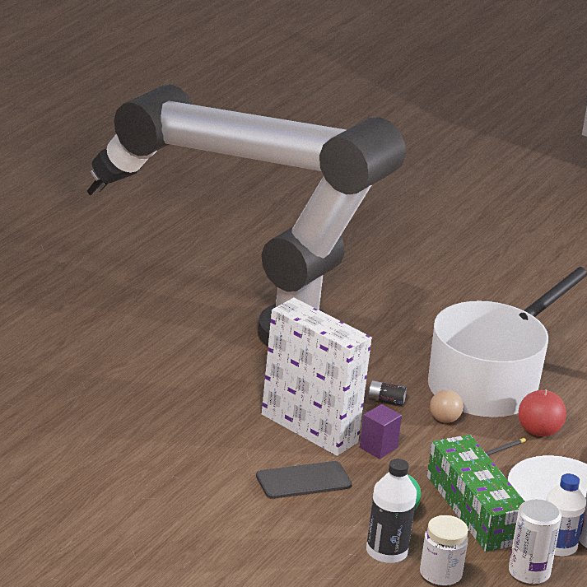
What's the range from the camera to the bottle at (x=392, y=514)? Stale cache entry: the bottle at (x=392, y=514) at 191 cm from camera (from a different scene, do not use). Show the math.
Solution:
Physical size ≈ 6.6 cm
Endpoints: (371, 507), (413, 513)
Size in pixels = √((413 − 371)² + (513 − 507)²) = 42 px
Focal length ≈ 2230 px
Depth = focal length × physical size / size in pixels = 2230 × 6.6 / 42 = 350.4 cm
